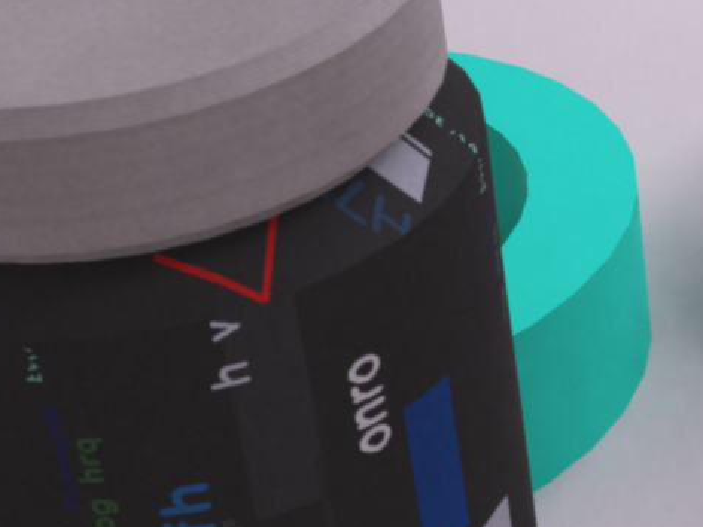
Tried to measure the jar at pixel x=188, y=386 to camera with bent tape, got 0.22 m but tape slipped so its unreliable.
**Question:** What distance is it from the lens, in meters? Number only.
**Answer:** 0.217

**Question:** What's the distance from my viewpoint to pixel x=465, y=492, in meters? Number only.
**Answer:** 0.239

